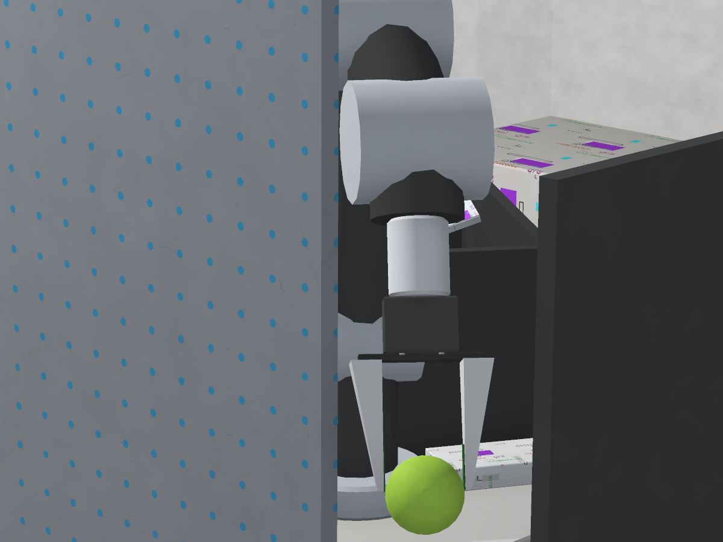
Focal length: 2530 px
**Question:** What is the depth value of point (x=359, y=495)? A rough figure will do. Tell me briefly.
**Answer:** In camera coordinates, point (x=359, y=495) has a depth of 2.4 meters.

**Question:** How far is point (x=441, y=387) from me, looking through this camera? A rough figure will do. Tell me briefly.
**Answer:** The camera is separated from point (x=441, y=387) by 2.6 meters.

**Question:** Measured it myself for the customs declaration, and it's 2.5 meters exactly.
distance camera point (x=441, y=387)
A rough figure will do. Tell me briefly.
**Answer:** Measured from the camera, point (x=441, y=387) is 2.5 meters away.

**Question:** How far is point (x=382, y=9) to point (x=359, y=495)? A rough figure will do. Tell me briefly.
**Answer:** The 3D distance between point (x=382, y=9) and point (x=359, y=495) comes to 0.5 meters.

